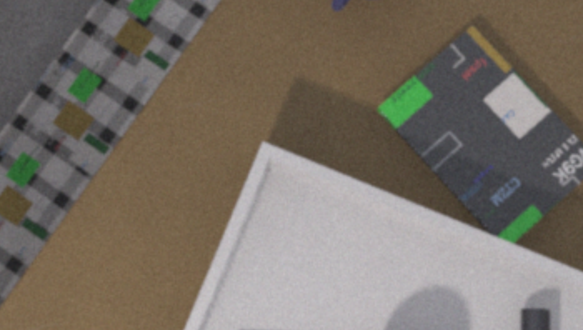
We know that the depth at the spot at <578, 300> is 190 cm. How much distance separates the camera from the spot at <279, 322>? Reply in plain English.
The depth of the spot at <279, 322> is 188 cm.
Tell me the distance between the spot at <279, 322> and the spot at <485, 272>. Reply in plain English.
The direct distance between the spot at <279, 322> and the spot at <485, 272> works out to 27 cm.
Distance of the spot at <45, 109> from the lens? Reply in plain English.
Measured from the camera, the spot at <45, 109> is 310 cm away.
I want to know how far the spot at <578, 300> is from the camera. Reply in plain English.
The range from the camera to the spot at <578, 300> is 190 cm.
